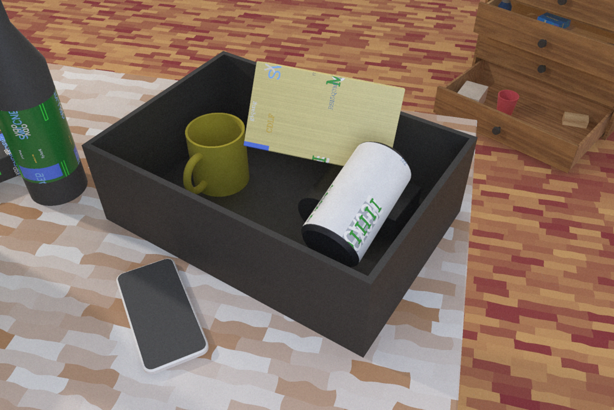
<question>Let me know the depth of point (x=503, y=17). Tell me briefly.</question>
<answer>1934 millimeters or so.</answer>
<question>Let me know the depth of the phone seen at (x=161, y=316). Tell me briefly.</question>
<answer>The camera is 640 millimeters from the phone seen at (x=161, y=316).</answer>
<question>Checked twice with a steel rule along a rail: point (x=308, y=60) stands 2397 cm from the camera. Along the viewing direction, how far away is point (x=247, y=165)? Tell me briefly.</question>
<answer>Its depth is about 796 millimeters.</answer>
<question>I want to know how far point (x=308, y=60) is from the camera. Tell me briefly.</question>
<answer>2397 cm can't be right. It looks like about 2397 millimeters.</answer>
